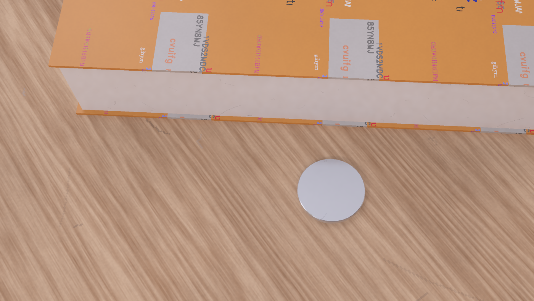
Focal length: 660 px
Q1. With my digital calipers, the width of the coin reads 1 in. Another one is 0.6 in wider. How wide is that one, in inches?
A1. 1.6

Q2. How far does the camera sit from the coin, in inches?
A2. 9.7

